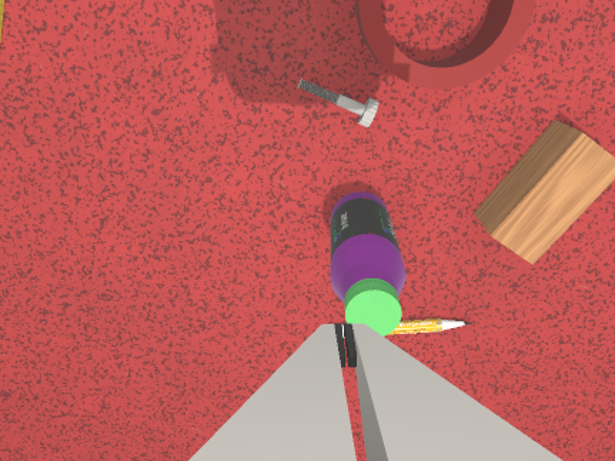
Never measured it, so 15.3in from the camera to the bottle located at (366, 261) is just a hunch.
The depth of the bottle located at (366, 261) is 11.2in.
